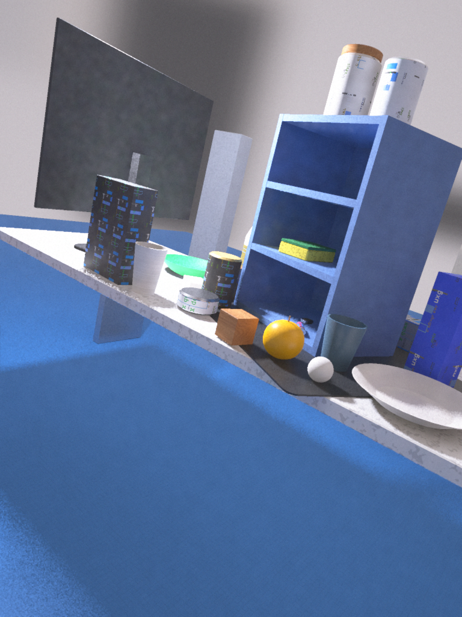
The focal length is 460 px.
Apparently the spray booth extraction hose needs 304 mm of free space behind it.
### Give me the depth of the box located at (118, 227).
Approximately 986 mm.

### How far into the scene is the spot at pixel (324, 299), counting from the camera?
The depth is 1129 mm.

